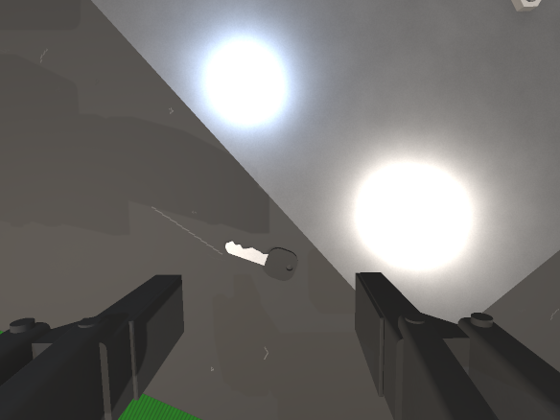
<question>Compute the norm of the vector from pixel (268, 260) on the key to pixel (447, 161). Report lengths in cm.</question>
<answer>12.3 cm</answer>
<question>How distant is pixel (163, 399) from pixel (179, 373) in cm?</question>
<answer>2.1 cm</answer>
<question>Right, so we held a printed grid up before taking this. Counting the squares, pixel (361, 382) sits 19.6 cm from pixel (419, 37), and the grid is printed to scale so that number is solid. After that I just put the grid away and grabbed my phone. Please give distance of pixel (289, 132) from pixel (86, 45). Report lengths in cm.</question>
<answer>11.3 cm</answer>
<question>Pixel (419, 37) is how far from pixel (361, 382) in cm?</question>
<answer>19.6 cm</answer>
